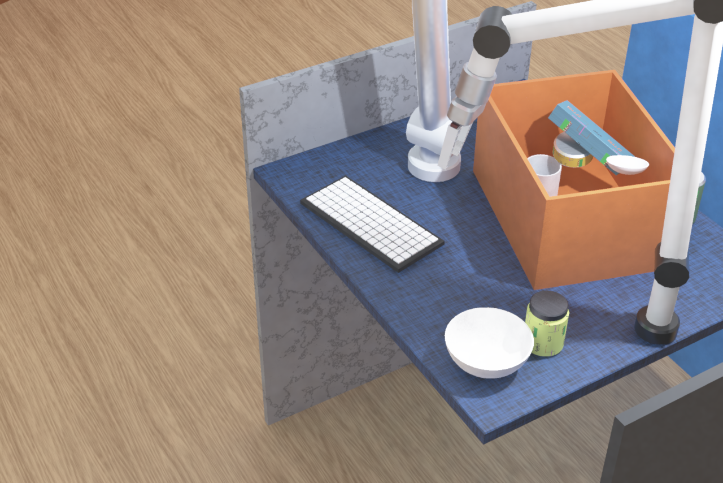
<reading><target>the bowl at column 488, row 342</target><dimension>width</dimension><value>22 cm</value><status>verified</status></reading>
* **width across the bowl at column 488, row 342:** 22 cm
